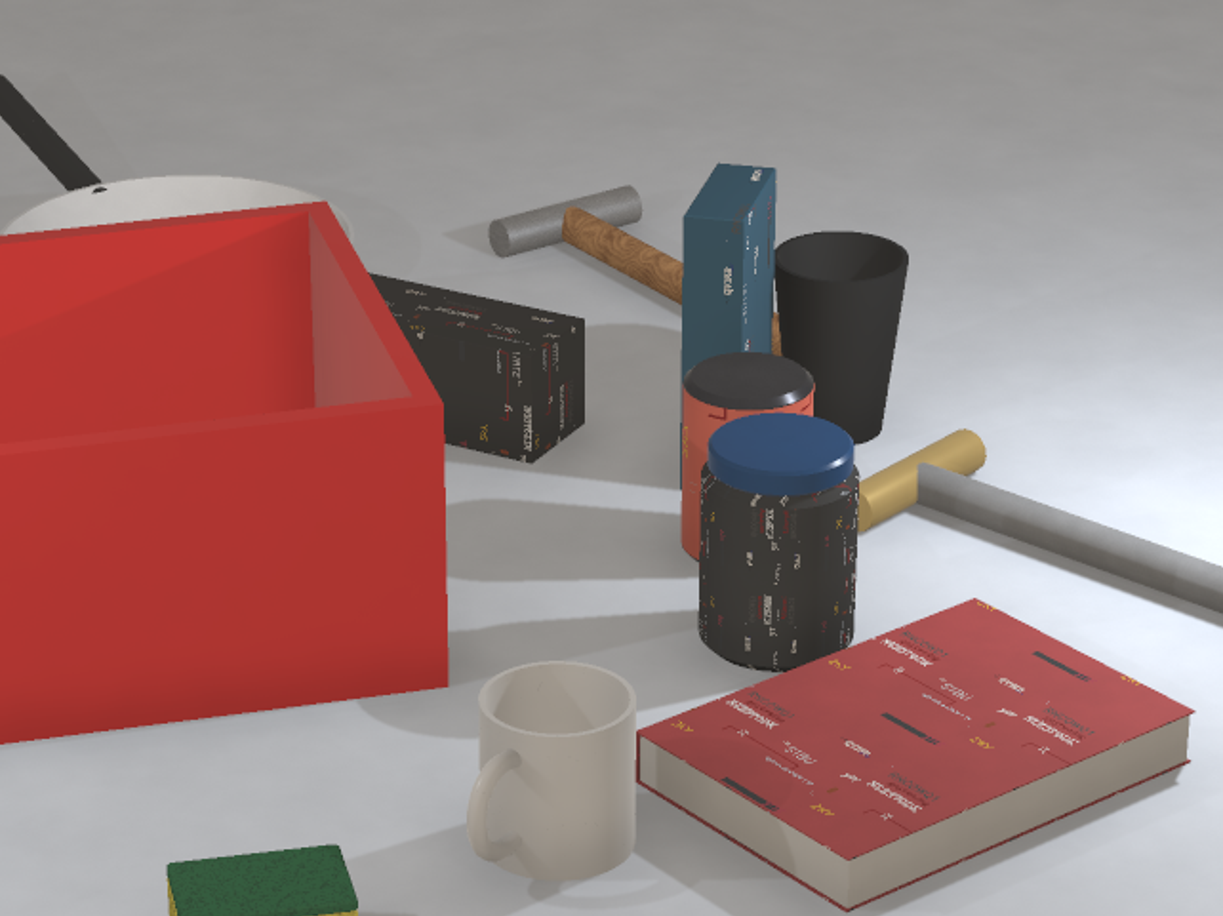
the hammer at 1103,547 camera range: 7.3 ft.
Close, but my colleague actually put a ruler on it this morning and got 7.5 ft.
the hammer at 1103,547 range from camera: 7.5 ft.
